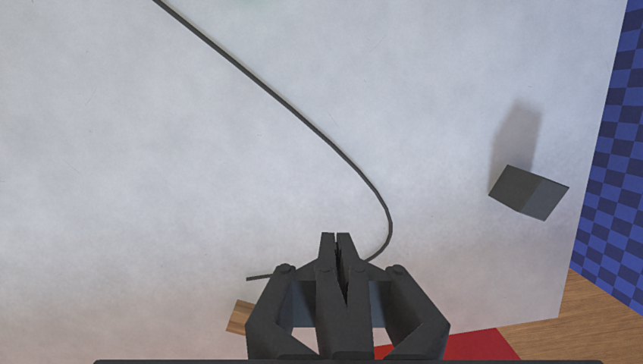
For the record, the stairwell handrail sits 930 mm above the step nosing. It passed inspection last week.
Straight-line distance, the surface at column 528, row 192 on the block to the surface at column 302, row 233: 264 mm.
